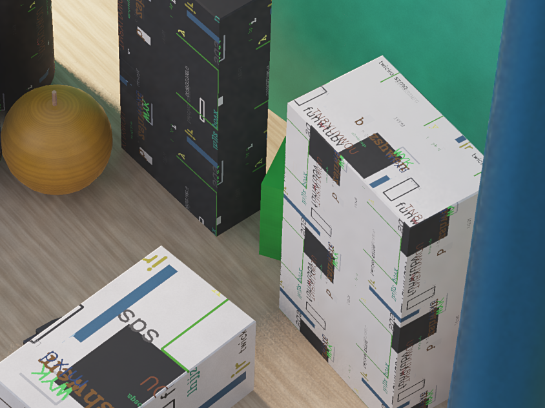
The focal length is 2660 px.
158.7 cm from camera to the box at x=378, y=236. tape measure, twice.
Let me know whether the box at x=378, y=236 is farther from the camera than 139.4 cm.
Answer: yes
